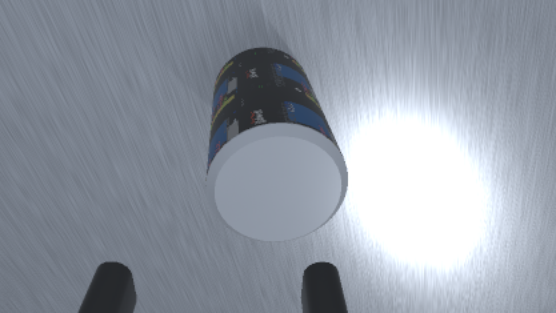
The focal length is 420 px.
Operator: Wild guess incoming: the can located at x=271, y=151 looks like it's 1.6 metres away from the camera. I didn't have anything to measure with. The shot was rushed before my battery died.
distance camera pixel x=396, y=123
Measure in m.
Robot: Measured from the camera, pixel x=396, y=123 is 0.319 metres away.
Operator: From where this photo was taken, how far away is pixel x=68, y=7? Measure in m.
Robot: In camera coordinates, pixel x=68, y=7 has a depth of 0.257 metres.
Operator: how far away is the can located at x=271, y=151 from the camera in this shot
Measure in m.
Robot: The can located at x=271, y=151 sits 0.18 metres from the camera.
